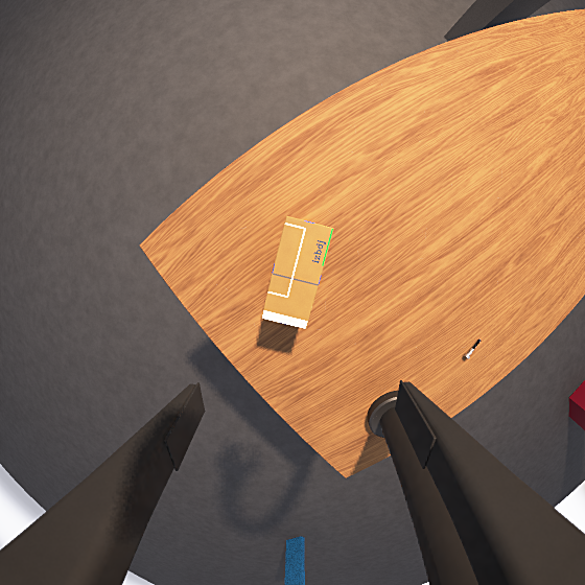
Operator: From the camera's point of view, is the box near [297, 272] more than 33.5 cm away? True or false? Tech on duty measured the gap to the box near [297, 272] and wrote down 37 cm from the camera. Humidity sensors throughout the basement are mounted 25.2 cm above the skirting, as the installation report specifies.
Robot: True.
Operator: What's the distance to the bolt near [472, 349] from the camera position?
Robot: 49.3 cm.
